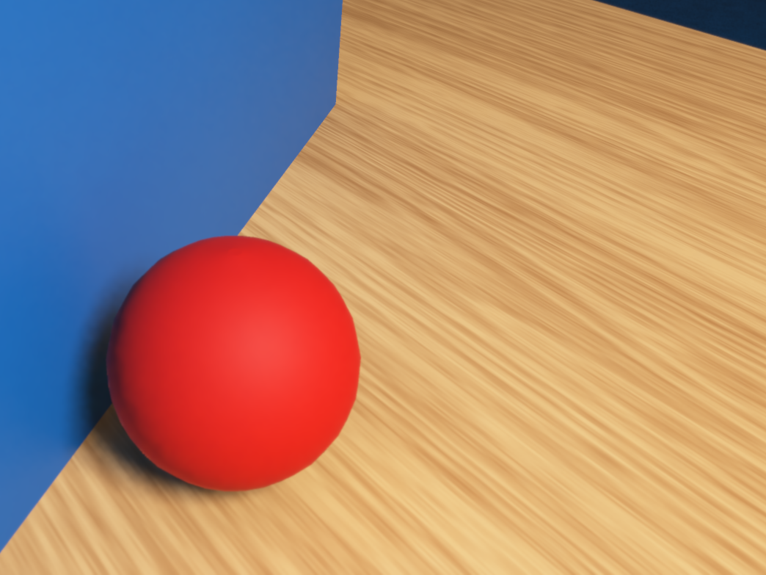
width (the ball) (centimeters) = 4.7
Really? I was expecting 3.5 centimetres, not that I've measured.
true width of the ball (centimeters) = 4.7
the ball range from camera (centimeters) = 16
